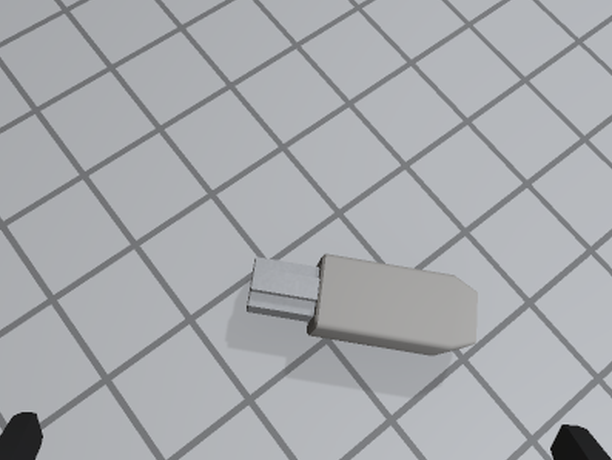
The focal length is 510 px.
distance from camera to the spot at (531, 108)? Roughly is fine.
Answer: I'd estimate 15 centimeters.
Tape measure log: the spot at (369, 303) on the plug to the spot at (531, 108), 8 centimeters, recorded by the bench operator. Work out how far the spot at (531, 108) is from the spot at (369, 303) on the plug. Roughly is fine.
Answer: It comes to 8 centimeters.
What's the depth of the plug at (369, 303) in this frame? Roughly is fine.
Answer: The camera is 11 centimeters from the plug at (369, 303).
